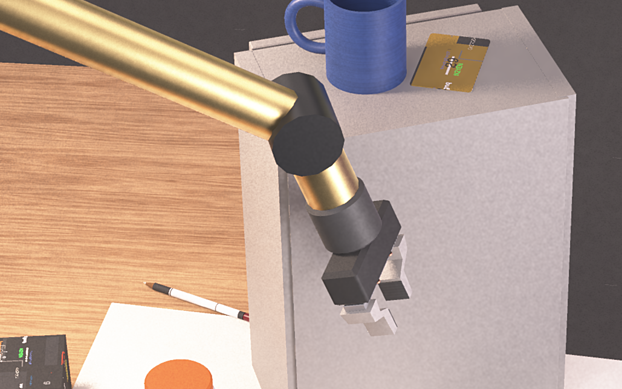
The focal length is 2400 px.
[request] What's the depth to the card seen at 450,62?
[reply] 2.08 meters
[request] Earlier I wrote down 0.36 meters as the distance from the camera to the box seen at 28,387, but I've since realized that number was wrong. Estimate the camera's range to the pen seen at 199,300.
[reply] 2.38 meters
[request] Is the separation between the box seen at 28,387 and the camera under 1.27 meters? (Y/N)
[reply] N
